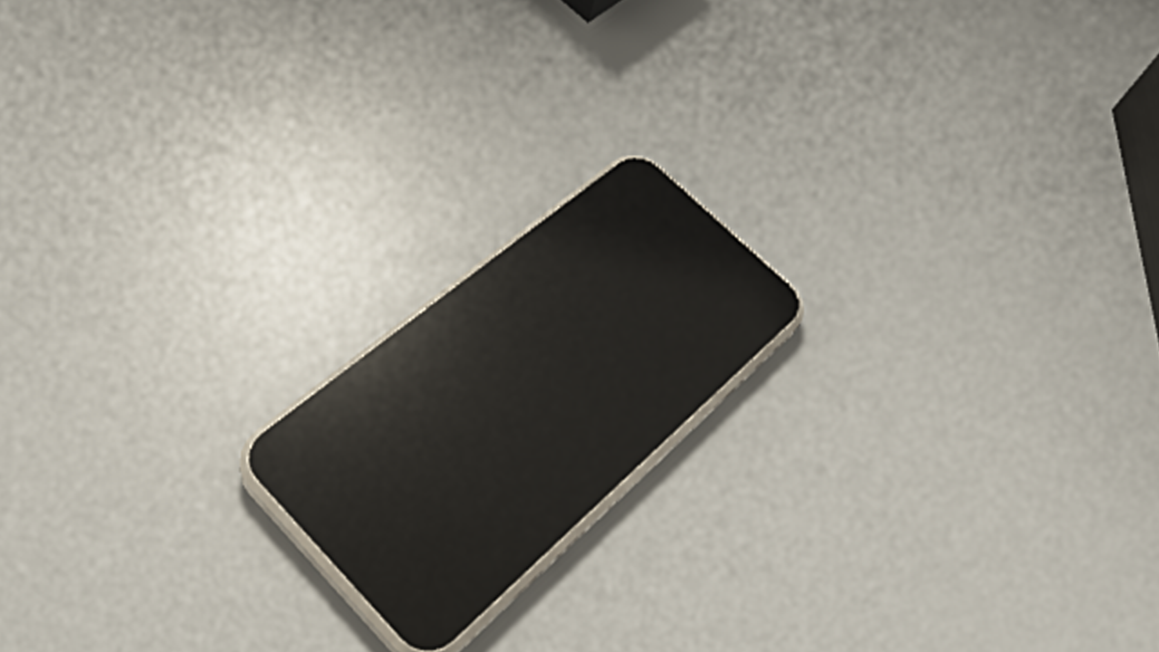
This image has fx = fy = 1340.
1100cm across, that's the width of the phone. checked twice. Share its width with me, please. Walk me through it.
1100cm can't be right, so I'll go by the picture.
Depth: about 33.9 cm
Edge pixels: (431, 299), (620, 497)
Size in the image = sqrt((620 - 431)^2 + (497 - 299)^2) = 274 px
True size = depth * size in the image / focal length = 33.9 * 274 / 1340 = 6.9 cm
